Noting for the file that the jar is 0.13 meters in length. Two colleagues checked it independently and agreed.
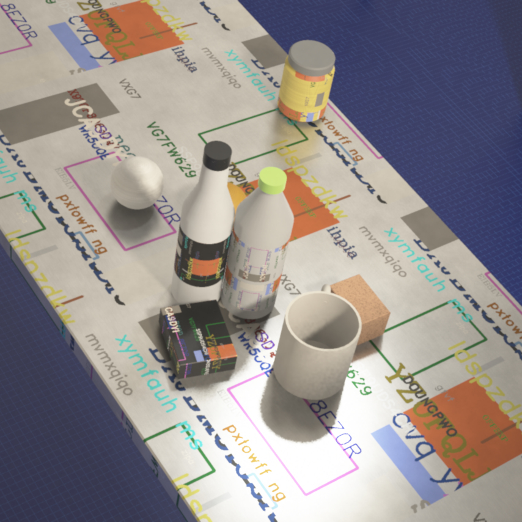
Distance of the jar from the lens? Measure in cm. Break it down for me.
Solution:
True span ≈ 13.0 cm (your figure)
Opposite edges: (297, 120), (315, 41)
Apparent span = sqrt((315 - 297)^2 + (120 - 41)^2) = 81 px
Focal length ≈ 1260 px
Distance from the camera = focal length * true span / apparent span = 1260 * 13.0 / 81 = 202.2 cm
